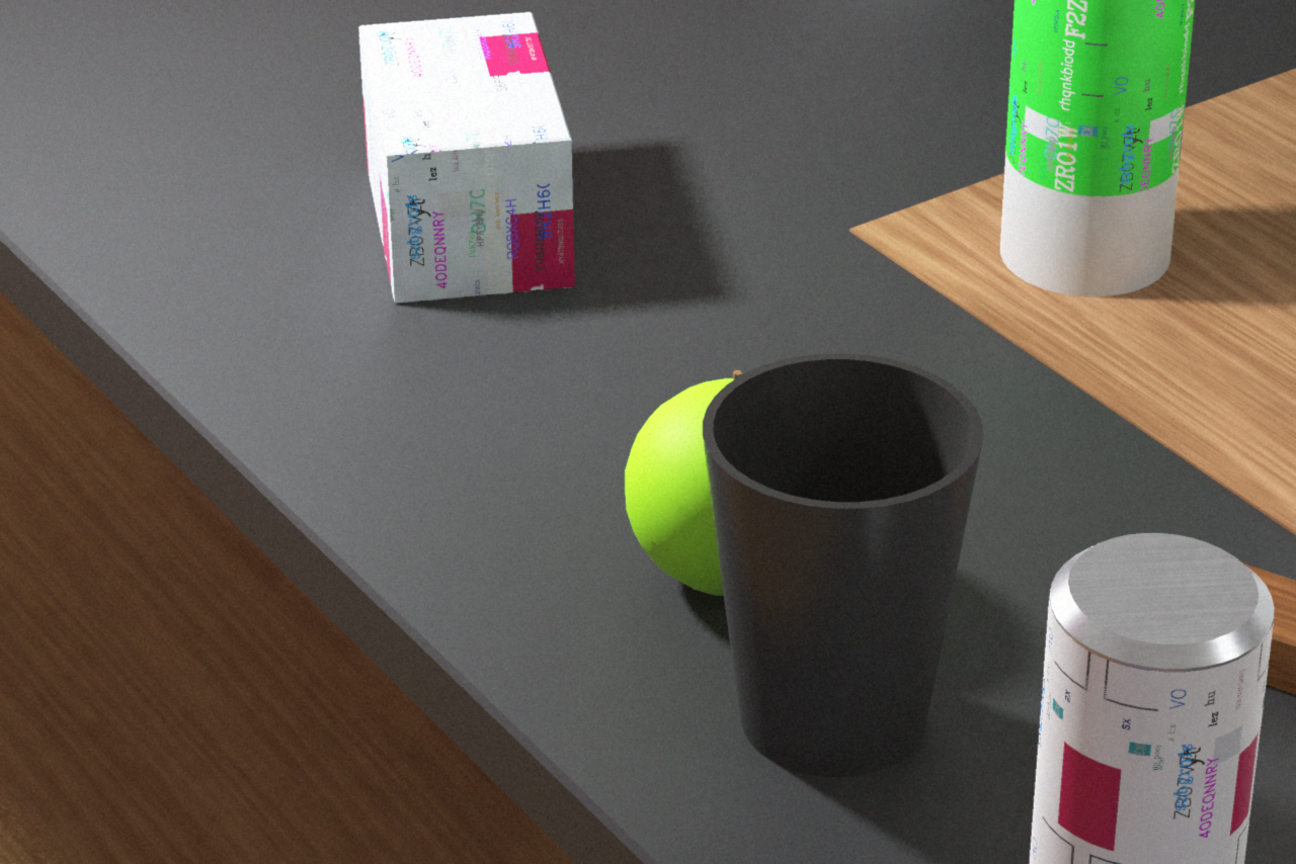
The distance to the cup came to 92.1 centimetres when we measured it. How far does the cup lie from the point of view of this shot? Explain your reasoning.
Depth = 92.1 cm (as stated)
There's nothing to calculate: the depth is 92.1 cm.
